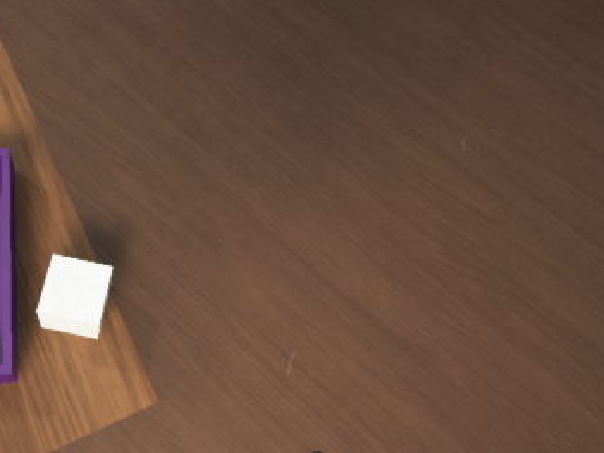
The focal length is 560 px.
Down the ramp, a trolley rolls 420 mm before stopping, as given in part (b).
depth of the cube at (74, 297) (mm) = 343
